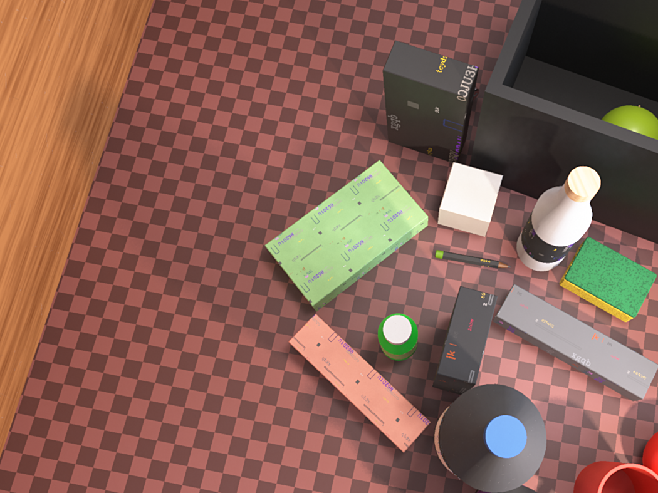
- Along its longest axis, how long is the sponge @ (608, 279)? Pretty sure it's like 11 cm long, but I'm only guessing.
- 9.5 cm
